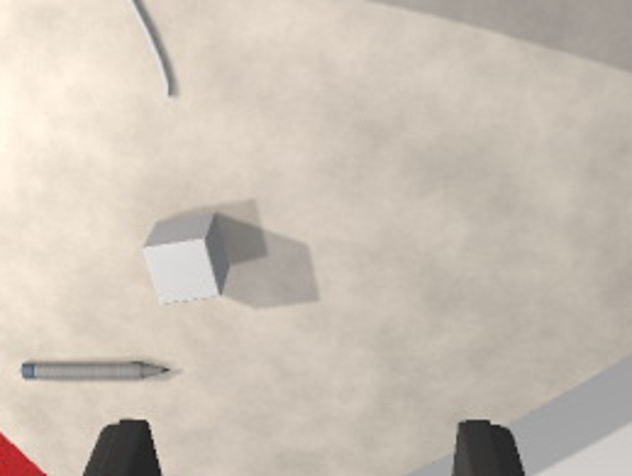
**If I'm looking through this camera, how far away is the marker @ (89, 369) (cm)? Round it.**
52 cm

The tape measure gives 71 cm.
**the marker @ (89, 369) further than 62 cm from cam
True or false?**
true

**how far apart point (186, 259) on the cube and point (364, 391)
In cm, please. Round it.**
27 cm

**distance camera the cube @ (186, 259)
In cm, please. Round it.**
60 cm

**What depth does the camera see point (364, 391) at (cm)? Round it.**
73 cm

